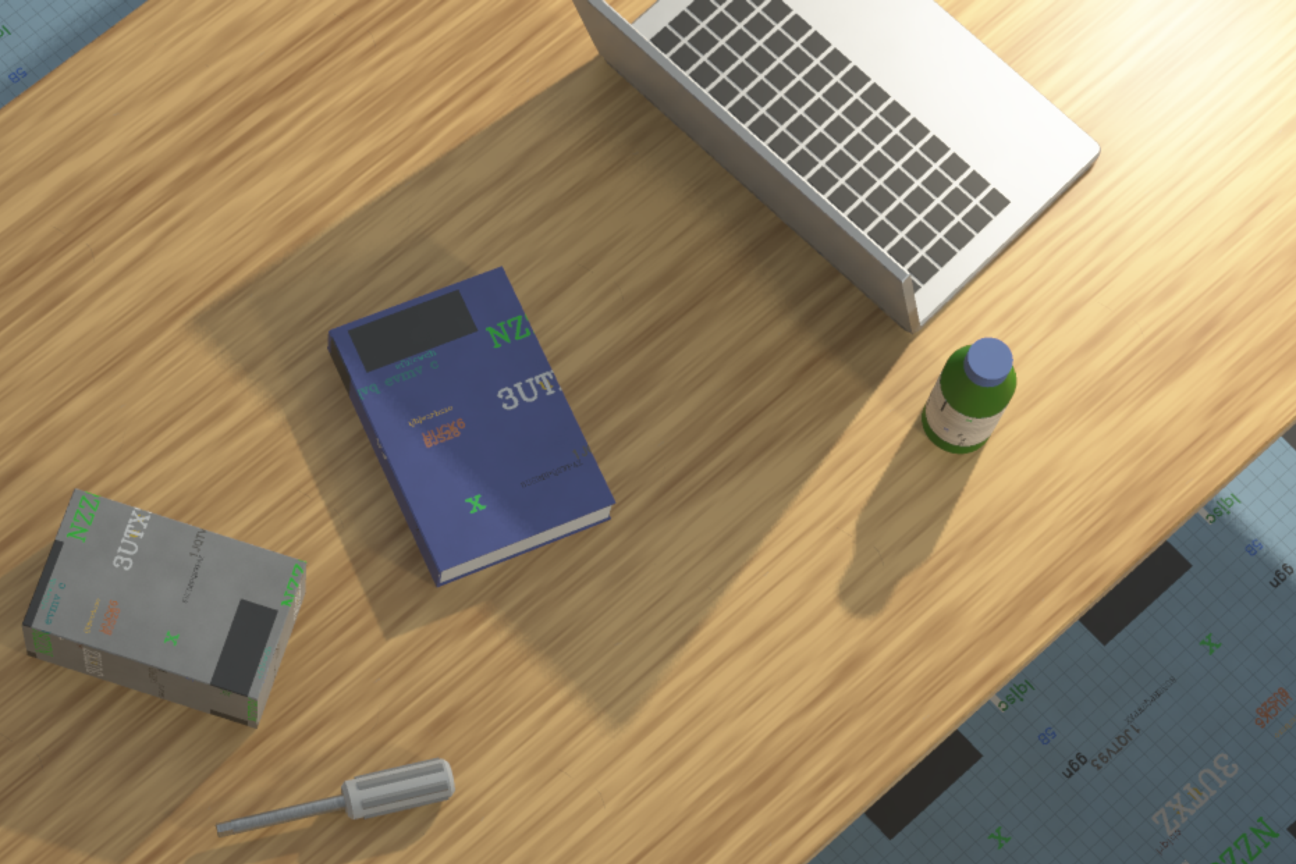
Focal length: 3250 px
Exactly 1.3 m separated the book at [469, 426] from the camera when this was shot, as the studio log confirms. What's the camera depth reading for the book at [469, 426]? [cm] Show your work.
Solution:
Depth = 130.0 cm (from the question)
So the depth is 130.0 cm.
